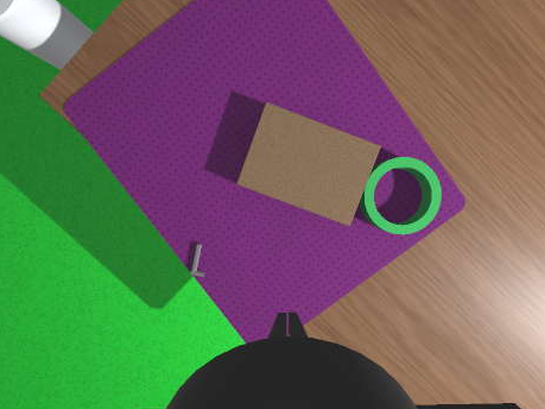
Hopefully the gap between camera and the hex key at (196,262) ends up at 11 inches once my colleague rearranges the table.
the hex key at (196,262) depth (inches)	14.6
